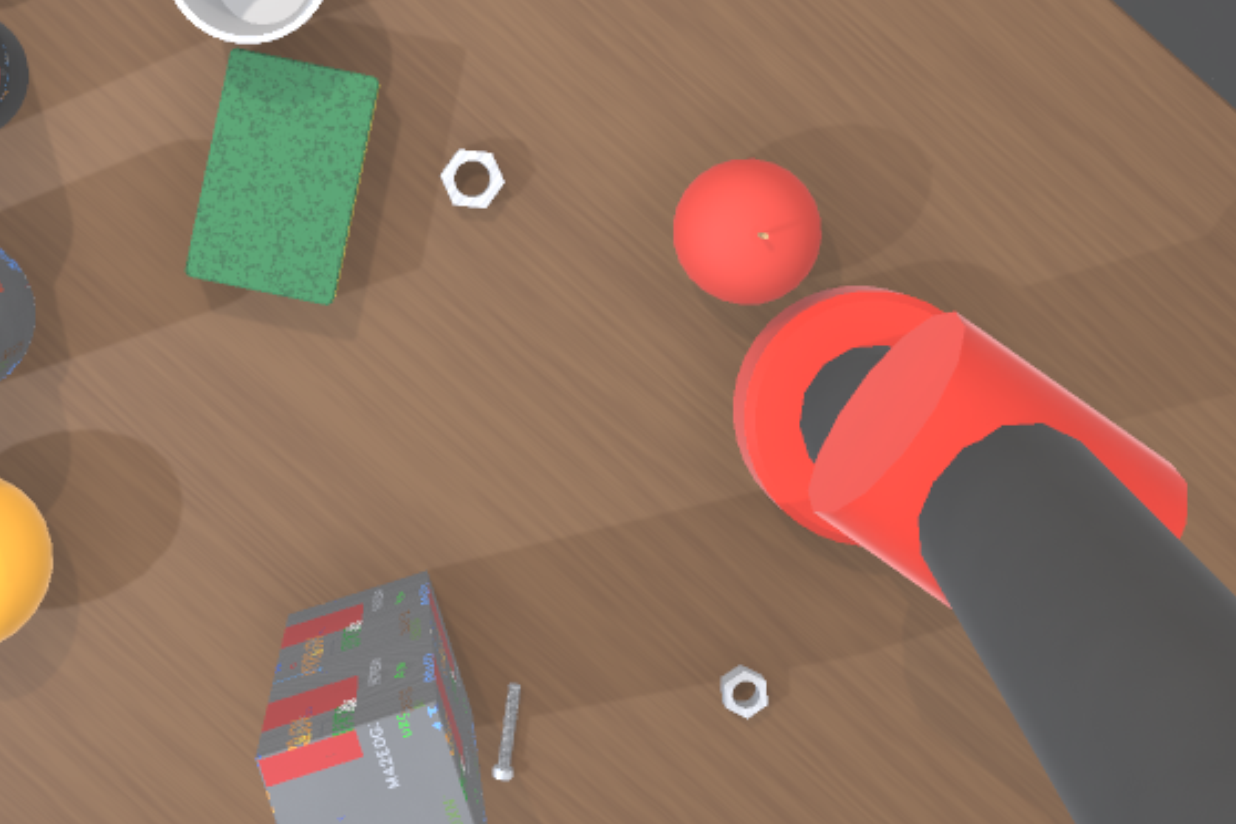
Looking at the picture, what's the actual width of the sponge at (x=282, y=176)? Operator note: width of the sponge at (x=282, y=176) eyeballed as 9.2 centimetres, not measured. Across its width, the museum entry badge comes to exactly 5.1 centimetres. About 6.7 centimetres.
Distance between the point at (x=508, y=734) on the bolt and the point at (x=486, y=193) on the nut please Roughly 25.1 centimetres.
